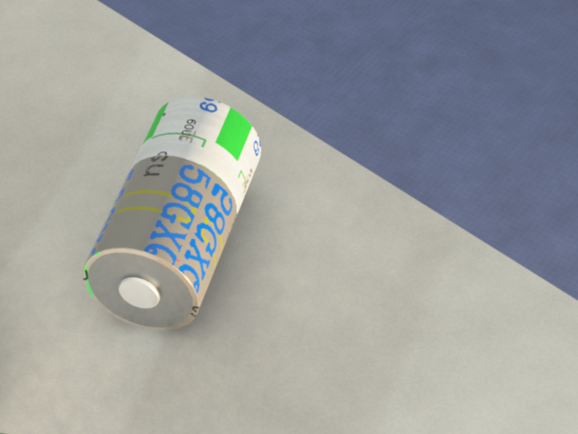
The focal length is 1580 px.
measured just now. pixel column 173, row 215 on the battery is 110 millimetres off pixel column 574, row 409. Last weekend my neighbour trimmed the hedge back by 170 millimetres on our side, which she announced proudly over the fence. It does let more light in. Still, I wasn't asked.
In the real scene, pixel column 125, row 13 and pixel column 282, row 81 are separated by 291 millimetres, point to point.
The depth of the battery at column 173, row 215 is 396 millimetres.
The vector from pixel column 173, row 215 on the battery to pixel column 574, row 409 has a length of 110 millimetres.
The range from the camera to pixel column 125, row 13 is 2422 millimetres.
